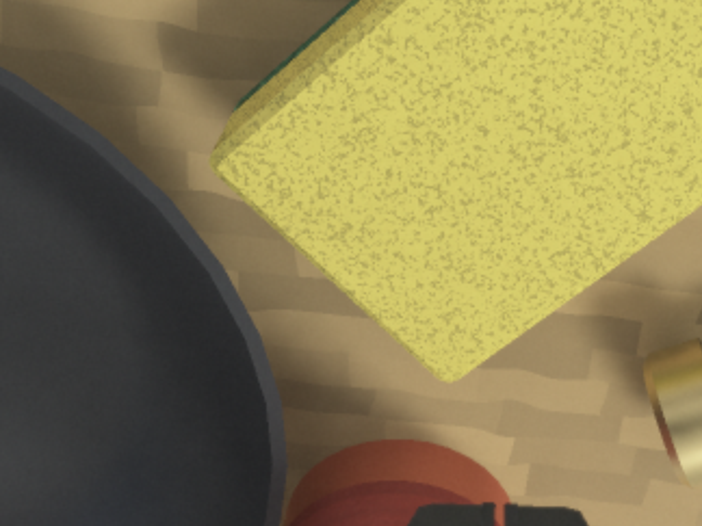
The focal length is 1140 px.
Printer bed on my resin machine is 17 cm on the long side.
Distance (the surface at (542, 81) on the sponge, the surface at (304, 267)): 8 cm.
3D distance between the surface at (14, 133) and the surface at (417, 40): 8 cm.
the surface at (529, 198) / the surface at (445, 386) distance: 7 cm.
